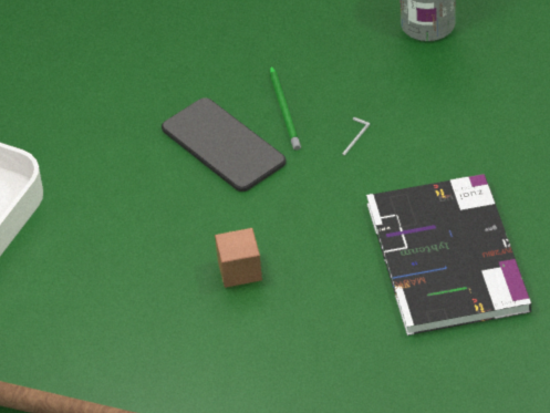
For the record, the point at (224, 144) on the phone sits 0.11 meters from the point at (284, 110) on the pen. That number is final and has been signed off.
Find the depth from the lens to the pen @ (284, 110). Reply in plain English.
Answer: Relative to the camera, the pen @ (284, 110) sits at a depth of 3.24 meters.
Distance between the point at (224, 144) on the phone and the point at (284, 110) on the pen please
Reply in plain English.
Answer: The vector from the point at (224, 144) on the phone to the point at (284, 110) on the pen has a length of 0.11 meters.
